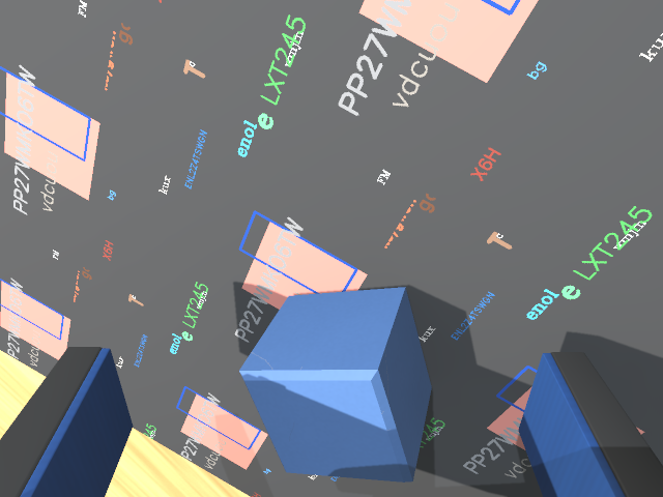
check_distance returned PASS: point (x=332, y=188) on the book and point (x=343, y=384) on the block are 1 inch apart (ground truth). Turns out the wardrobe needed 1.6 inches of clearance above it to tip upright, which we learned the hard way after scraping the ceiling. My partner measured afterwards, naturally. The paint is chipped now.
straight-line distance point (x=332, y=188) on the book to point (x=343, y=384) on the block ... 1 inch
